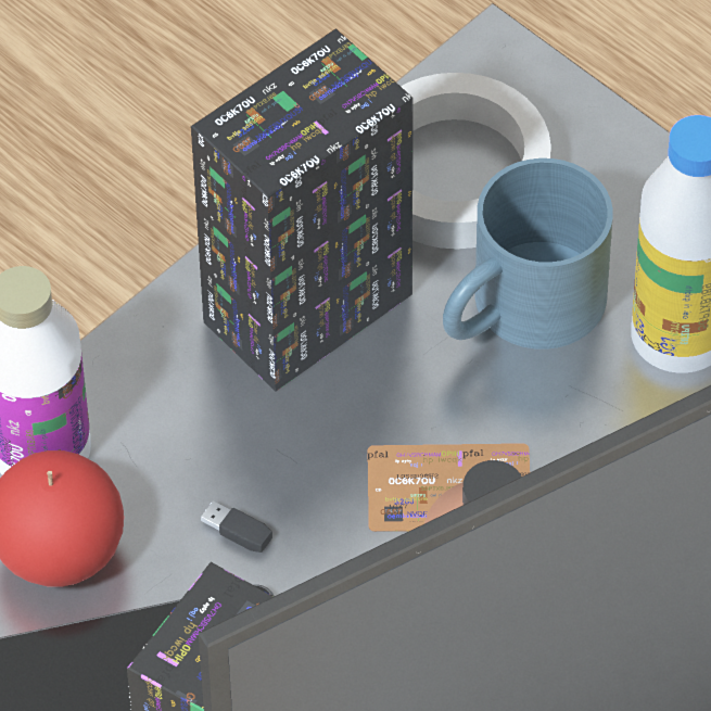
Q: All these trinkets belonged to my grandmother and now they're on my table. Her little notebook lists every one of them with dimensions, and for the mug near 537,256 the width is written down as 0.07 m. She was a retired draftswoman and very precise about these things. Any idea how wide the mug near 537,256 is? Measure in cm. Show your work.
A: Real span = 7.0 cm (your figure)
Answer: 7.0 cm
